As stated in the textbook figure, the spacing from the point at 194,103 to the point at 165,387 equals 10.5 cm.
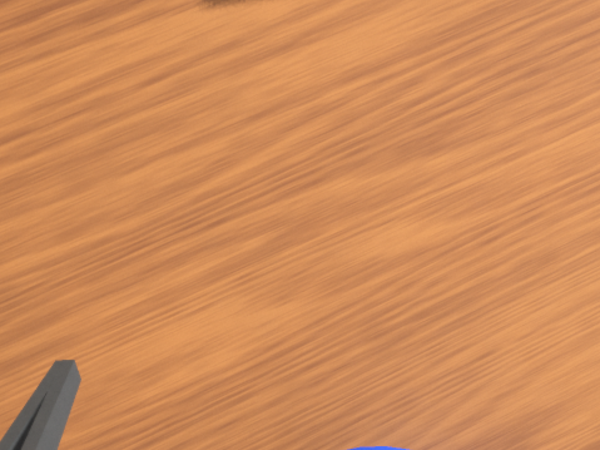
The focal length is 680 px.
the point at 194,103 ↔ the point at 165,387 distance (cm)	10.5
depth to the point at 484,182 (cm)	26.1
